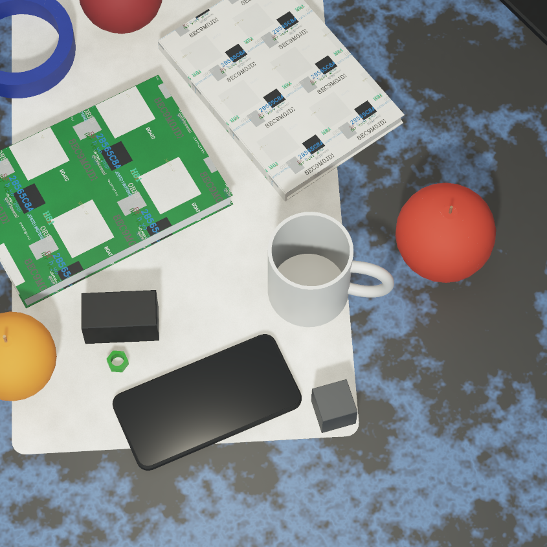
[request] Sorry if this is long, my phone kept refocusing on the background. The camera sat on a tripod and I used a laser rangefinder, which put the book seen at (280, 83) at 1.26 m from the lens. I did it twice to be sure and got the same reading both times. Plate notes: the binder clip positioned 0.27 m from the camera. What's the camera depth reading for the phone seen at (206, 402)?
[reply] About 1.17 m.
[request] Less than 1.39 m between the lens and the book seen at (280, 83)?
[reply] Yes.
